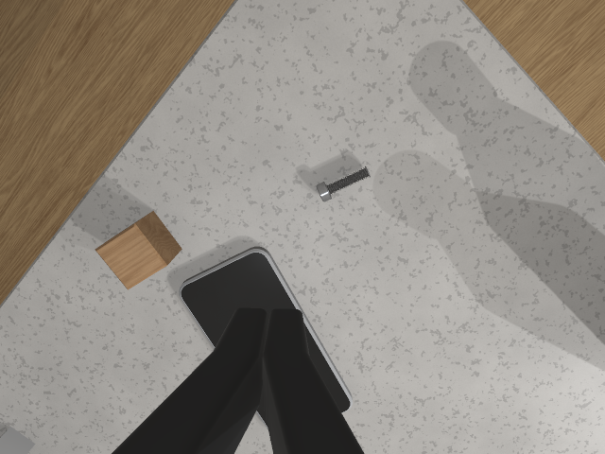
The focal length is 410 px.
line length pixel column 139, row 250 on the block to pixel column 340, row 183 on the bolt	0.133 metres
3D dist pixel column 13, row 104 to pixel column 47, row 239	0.404 metres
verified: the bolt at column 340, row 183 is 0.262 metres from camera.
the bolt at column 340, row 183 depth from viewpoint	0.262 metres
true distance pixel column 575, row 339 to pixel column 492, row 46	0.216 metres
